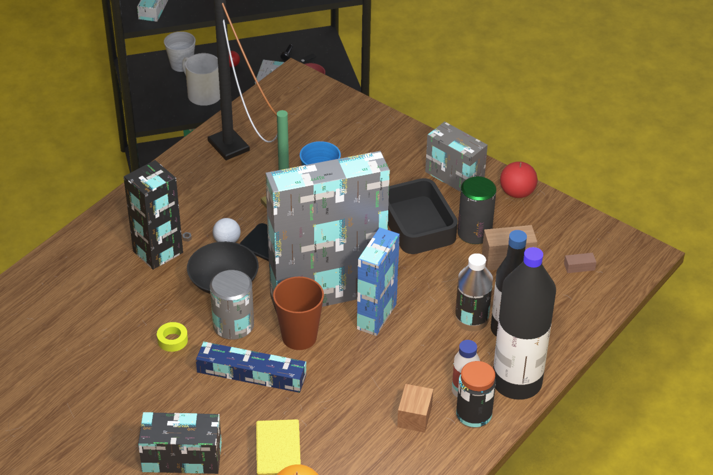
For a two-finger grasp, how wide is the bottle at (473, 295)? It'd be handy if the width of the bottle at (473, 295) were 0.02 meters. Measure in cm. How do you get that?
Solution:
Distance from the camera ≈ 268.0 cm
Edges: (457, 290), (490, 293)
Size in the image = √((490 − 457)² + (293 − 290)²) = 33 px
Focal length ≈ 1520 px
True size = distance from the camera × size in the image ÷ focal length = 268.0 × 33 ÷ 1520 = 5.8 cm
